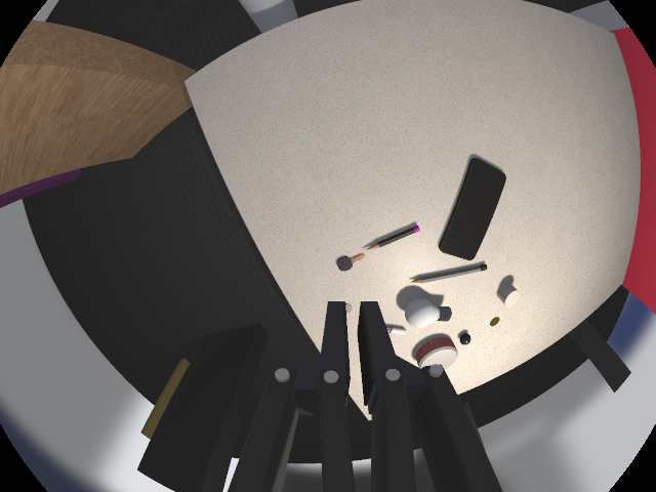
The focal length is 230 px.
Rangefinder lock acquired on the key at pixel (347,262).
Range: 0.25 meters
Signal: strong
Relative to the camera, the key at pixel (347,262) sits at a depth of 0.25 meters.
